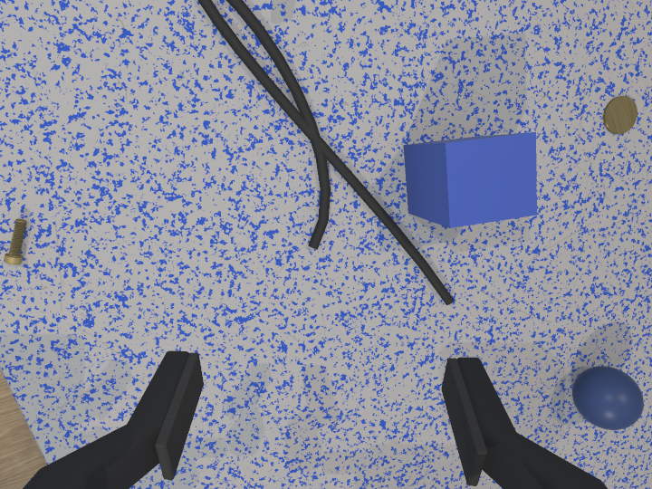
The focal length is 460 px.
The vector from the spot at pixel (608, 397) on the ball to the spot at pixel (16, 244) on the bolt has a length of 13.7 inches.
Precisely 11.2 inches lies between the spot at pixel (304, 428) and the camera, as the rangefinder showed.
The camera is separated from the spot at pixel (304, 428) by 11.2 inches.
